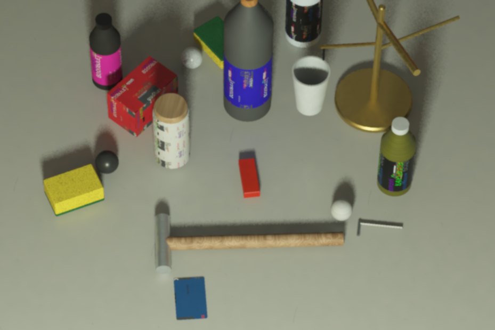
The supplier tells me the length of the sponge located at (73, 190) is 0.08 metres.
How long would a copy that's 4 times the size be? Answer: It works out to 0.32 metres.
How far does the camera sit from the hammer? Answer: Depth: 3.37 metres.
